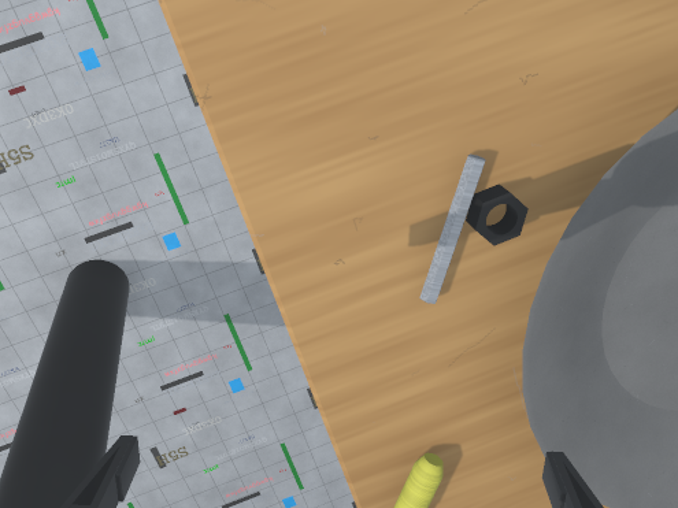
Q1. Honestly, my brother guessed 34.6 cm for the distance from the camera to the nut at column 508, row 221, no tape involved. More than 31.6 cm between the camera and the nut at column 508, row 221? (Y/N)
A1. N

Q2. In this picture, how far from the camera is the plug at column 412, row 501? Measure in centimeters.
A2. 31 cm

